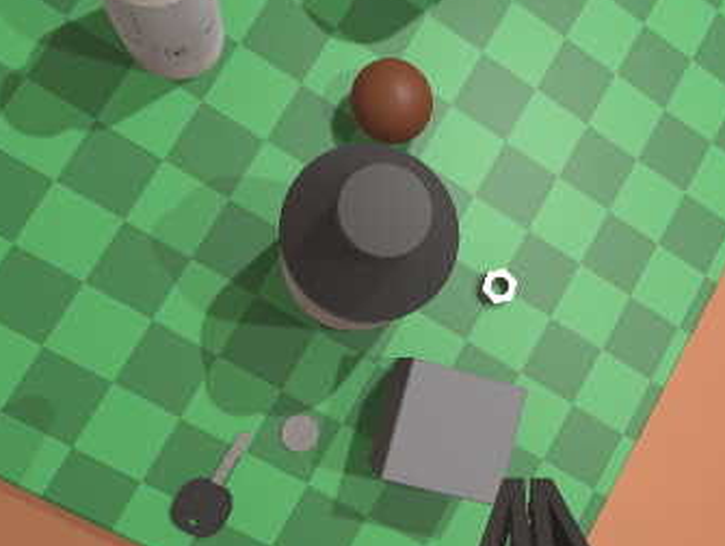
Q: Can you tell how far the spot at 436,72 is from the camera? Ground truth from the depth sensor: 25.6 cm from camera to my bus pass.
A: 39.2 cm
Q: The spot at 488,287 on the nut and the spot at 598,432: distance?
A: 10 cm
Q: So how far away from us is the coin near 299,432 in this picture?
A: 36.3 cm
